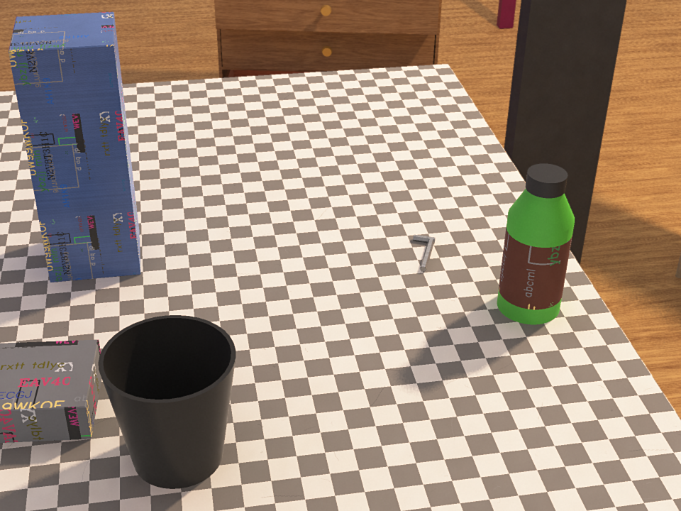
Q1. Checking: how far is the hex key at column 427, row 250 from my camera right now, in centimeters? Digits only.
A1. 89

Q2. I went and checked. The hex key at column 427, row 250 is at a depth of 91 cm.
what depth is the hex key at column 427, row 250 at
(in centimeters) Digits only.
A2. 91

